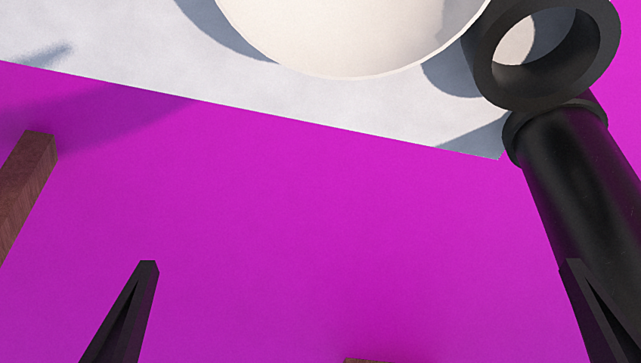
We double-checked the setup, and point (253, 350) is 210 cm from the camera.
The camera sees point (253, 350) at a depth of 210 cm.
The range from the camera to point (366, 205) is 144.5 cm.
